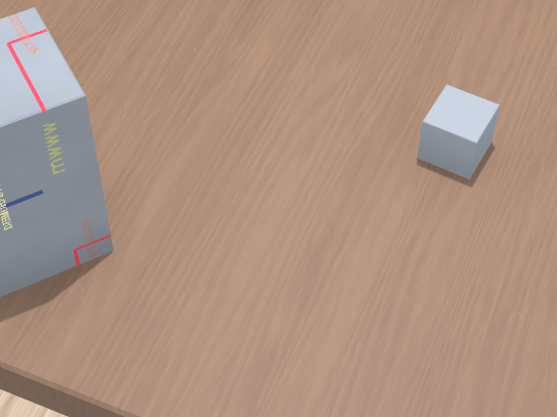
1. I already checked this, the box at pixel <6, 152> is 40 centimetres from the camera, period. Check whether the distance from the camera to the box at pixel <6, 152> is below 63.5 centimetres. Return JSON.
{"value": true}
